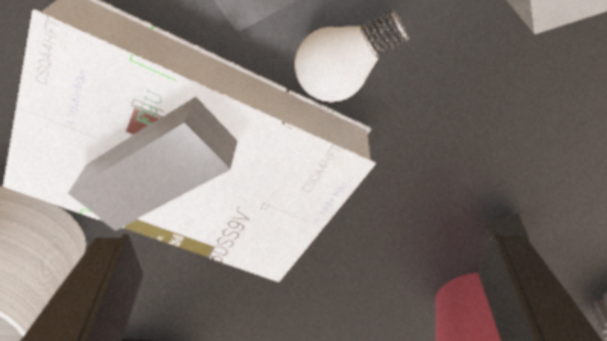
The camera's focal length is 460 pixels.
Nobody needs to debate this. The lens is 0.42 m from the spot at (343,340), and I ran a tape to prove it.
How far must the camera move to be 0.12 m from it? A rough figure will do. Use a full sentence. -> It works out to 0.3 m.
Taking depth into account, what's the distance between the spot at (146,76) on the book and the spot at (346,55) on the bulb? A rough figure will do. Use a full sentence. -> The direct distance between the spot at (146,76) on the book and the spot at (346,55) on the bulb works out to 0.09 m.
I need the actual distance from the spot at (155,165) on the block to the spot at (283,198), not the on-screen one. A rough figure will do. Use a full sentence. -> The spot at (155,165) on the block and the spot at (283,198) are 0.07 m apart.
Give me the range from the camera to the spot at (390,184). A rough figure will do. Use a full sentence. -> The distance between the lens and the spot at (390,184) is 0.3 m.
